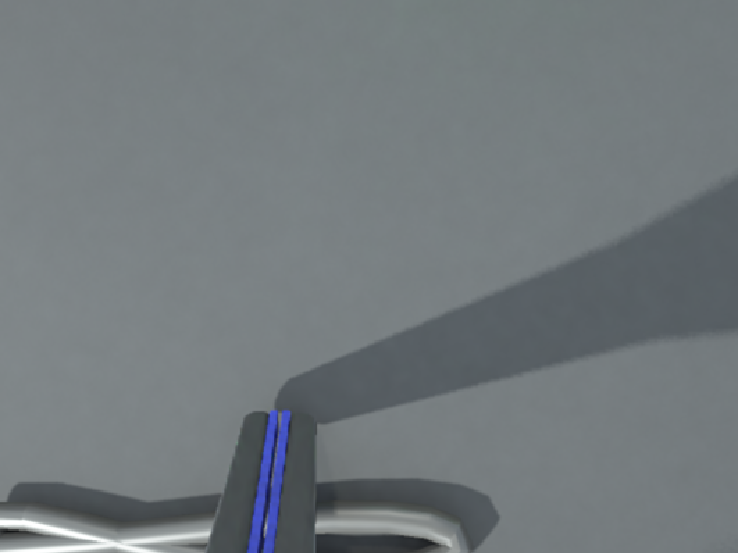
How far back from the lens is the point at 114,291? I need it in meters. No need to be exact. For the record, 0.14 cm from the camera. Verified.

About 0.14 m, going by the photo. Is 0.14 cm a typo?

